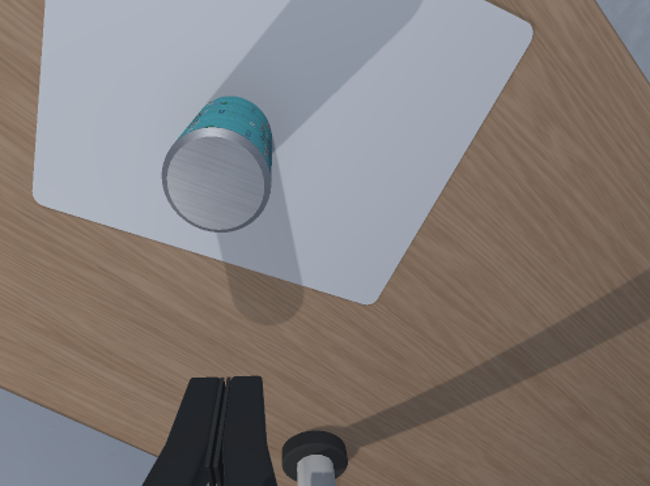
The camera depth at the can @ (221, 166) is 0.242 m.
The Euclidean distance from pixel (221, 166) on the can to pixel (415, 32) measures 0.196 m.
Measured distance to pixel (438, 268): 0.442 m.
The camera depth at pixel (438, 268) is 0.442 m.
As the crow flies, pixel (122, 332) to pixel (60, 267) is 0.096 m.
